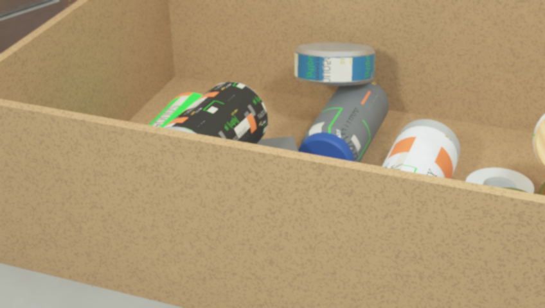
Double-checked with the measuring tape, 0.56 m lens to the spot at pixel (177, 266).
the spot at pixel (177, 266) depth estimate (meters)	0.56
